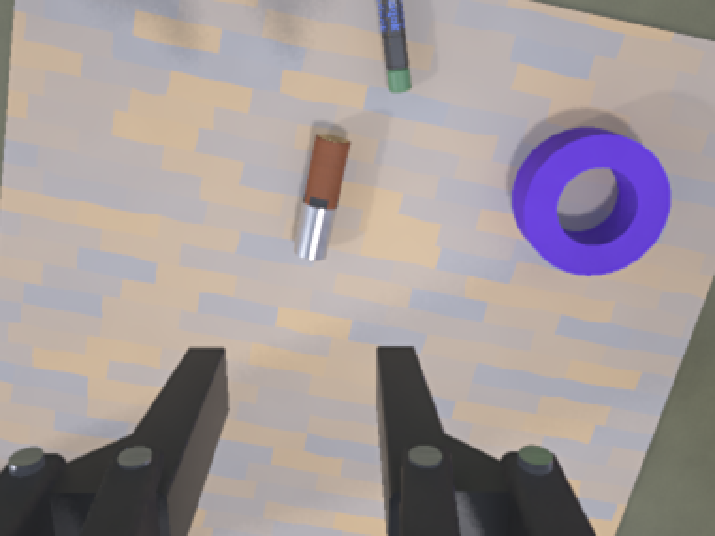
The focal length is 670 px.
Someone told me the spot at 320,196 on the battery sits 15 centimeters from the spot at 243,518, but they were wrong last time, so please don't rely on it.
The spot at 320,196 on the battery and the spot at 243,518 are 17 centimeters apart.
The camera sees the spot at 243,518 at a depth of 33 centimeters.
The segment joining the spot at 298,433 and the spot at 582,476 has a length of 14 centimeters.
